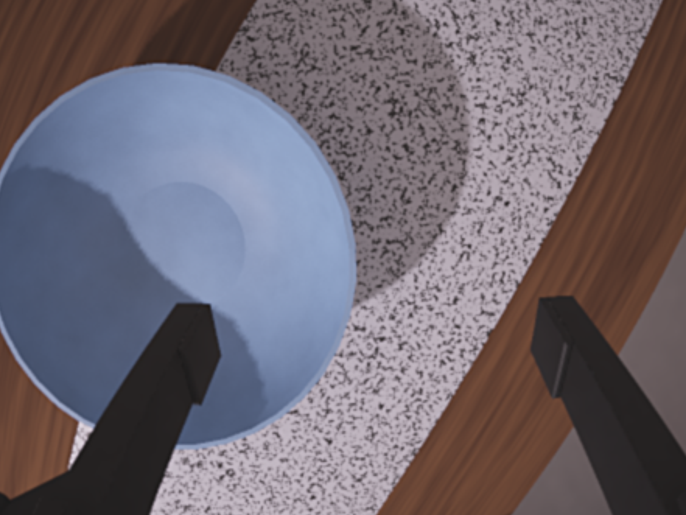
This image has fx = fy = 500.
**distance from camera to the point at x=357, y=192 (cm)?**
27.8

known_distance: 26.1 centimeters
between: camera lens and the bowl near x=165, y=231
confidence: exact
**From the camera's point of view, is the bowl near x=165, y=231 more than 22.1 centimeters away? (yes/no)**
yes

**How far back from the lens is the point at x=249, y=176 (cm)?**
25.3

